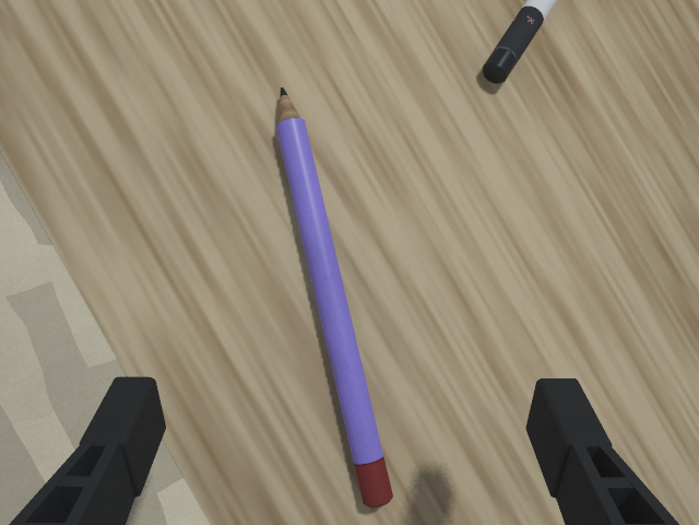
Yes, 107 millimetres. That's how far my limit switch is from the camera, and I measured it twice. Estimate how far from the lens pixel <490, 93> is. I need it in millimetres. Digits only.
204

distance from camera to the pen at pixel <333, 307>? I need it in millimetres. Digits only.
172

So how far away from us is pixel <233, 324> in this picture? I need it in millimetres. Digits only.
175

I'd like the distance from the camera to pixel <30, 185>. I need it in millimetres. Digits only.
169

